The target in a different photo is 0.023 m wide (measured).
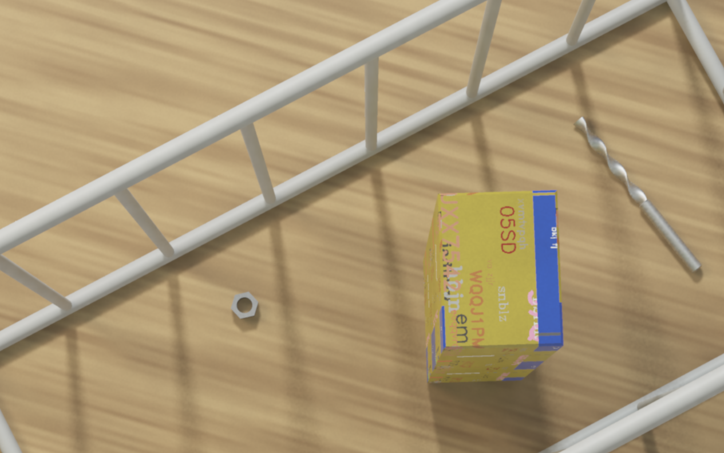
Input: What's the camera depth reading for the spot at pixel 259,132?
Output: 0.908 m
